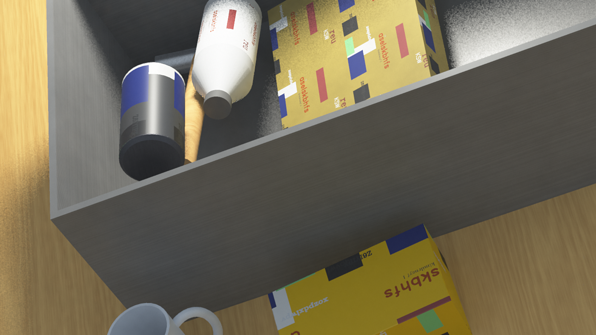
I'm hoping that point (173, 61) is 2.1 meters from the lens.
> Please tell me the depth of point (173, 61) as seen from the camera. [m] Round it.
2.2 meters
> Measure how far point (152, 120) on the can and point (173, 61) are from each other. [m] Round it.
0.3 meters
